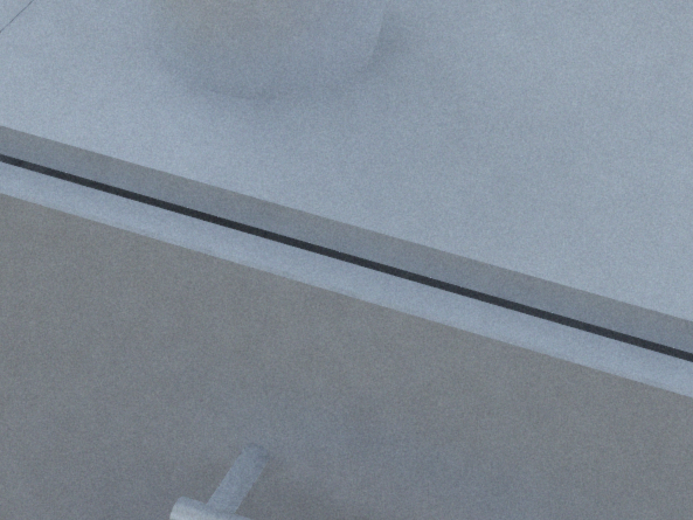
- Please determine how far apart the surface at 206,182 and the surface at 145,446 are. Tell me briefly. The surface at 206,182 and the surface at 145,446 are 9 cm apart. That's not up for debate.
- The distance from the surface at 206,182 to the surface at 145,446 is 9 cm.
